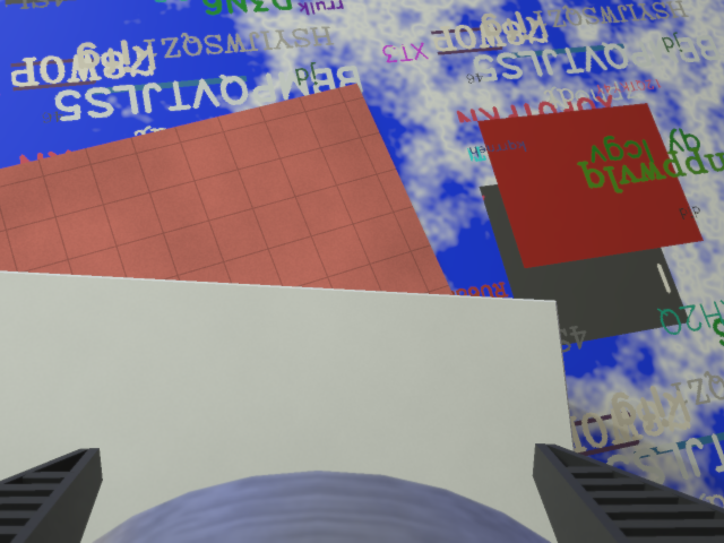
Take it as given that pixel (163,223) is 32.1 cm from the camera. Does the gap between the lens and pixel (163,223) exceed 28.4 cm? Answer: Yes
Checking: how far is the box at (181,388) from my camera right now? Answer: It's 22.2 cm away.
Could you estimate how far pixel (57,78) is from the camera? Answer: That's 33.6 cm.
